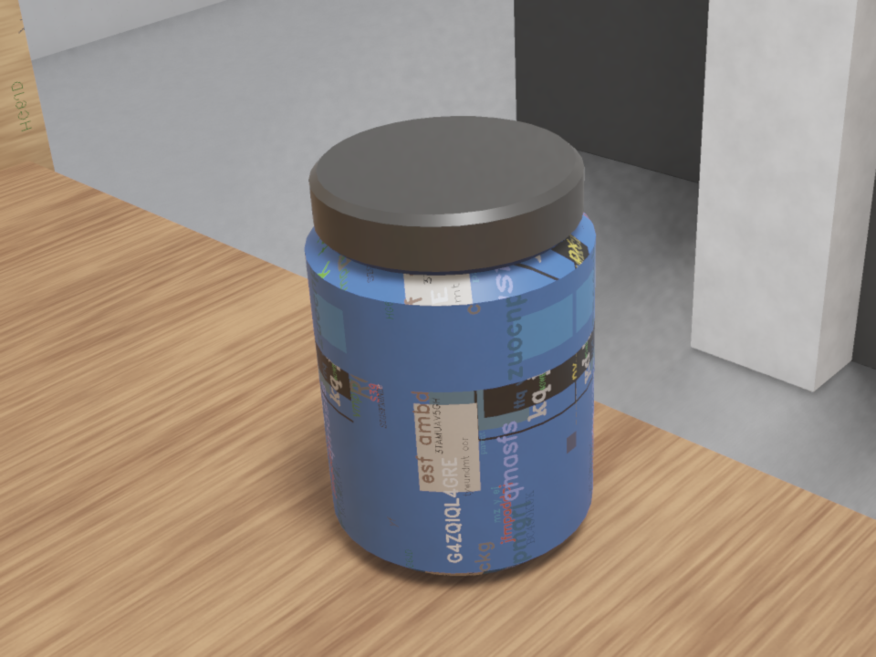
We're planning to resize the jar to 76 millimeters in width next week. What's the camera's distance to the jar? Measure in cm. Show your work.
True size ~ 6.9 cm
Endpoints: (315, 345), (594, 345)
Apparent size = 594 - 315 = 279 px
Focal length ~ 1270 px
Distance = focal length * true size / apparent size = 1270 * 6.9 / 279 = 31.4 cm
